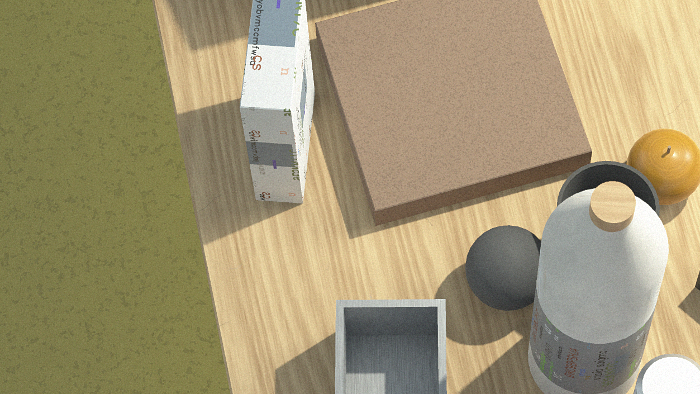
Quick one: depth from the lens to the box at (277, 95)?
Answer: 171 centimeters.
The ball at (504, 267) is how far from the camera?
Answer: 177 centimeters.
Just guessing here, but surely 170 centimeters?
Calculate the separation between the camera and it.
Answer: 177 centimeters.
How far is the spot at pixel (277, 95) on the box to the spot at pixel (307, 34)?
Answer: 10 centimeters.
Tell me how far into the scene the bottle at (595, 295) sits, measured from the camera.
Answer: 157 centimeters.
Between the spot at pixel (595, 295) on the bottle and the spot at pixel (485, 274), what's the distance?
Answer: 21 centimeters.
